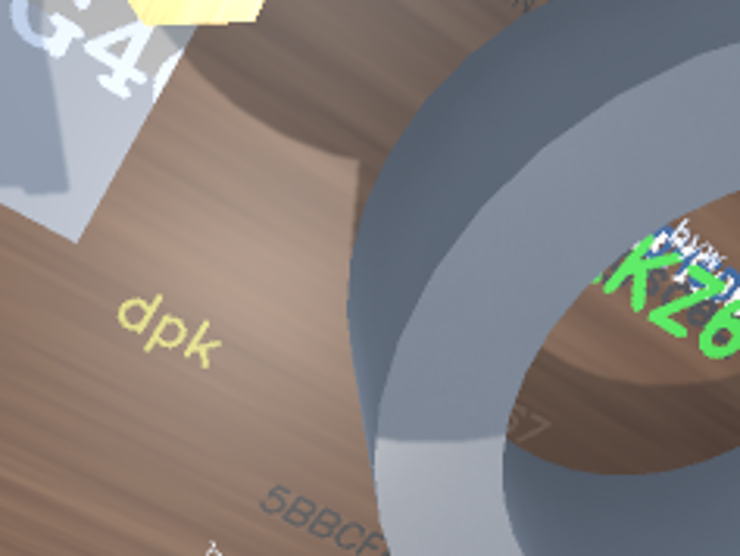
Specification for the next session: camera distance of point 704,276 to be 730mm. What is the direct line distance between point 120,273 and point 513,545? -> about 78mm
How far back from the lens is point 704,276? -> about 186mm
